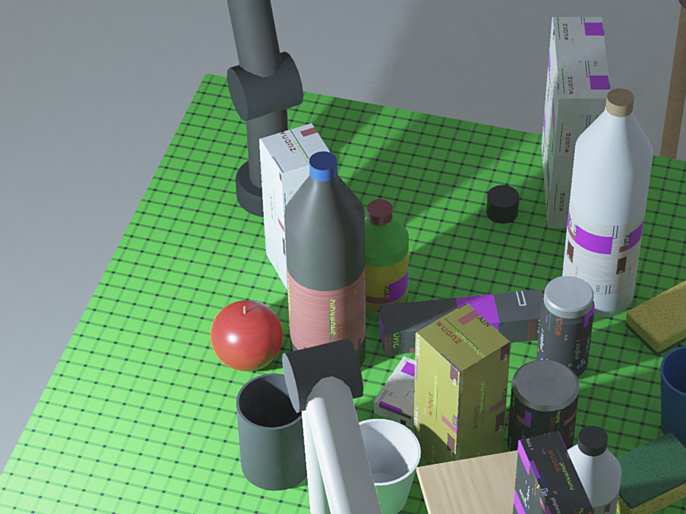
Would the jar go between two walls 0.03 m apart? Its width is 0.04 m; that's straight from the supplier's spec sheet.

no

